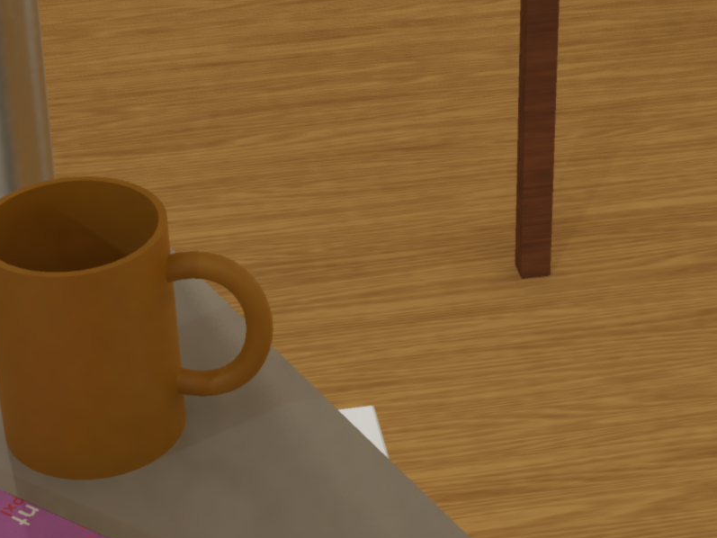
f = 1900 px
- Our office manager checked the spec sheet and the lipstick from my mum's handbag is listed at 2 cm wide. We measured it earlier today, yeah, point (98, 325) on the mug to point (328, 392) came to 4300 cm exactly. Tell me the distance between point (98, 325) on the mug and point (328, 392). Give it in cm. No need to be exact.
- That 4300 cm doesn't fit this picture. I'd estimate 241 cm.
